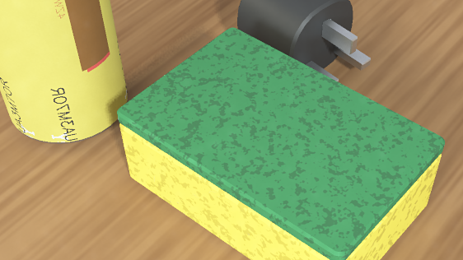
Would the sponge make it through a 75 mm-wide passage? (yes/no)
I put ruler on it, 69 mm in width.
yes
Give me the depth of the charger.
~281 mm
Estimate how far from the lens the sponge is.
~229 mm
